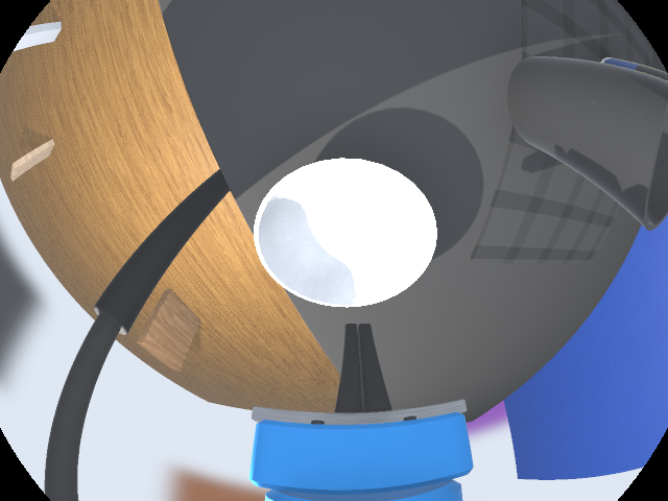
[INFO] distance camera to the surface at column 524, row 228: 15.6 centimetres.
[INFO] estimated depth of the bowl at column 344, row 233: 16.6 centimetres.
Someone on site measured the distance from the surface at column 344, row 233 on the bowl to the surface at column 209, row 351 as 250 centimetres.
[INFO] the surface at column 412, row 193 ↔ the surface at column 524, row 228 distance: 12.5 centimetres.
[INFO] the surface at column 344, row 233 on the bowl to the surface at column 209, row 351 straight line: 250 centimetres.
